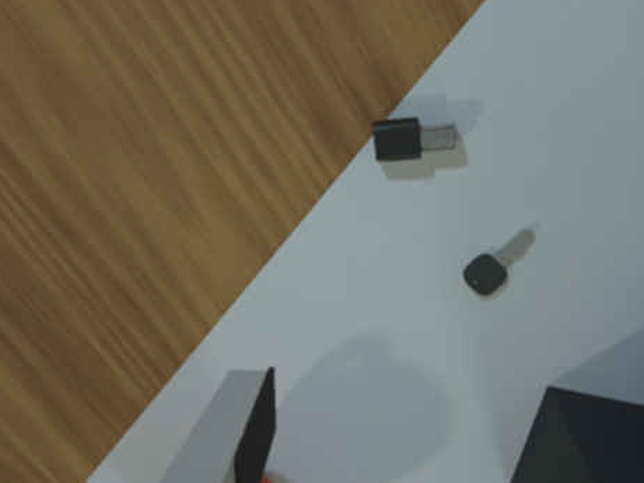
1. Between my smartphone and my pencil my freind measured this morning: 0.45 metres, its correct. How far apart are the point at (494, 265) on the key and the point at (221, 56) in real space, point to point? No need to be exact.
0.15 metres
